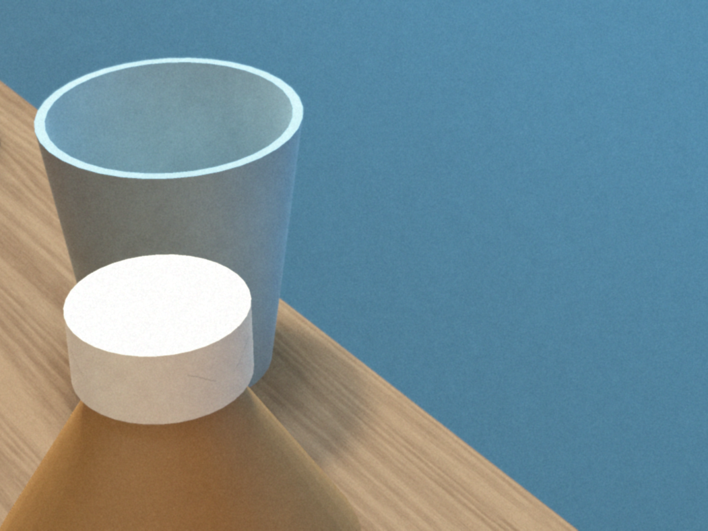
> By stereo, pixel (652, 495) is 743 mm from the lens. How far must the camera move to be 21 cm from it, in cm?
53.3 cm
